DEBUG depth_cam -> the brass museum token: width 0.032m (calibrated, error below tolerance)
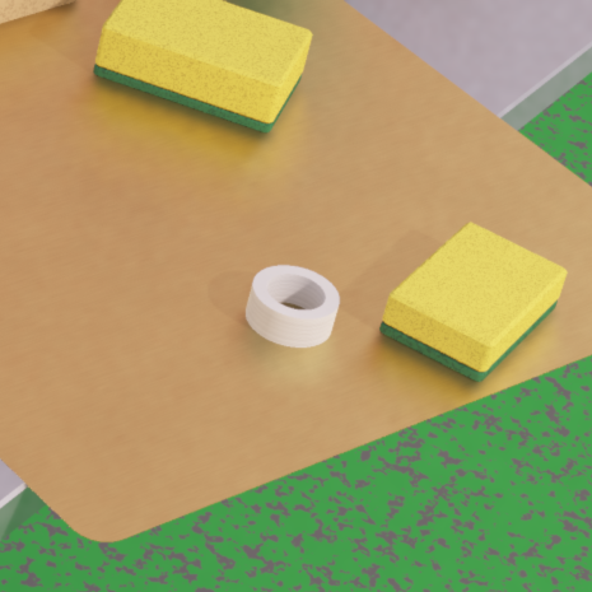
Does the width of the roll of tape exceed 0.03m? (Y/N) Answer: Y
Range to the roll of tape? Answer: 1.63m
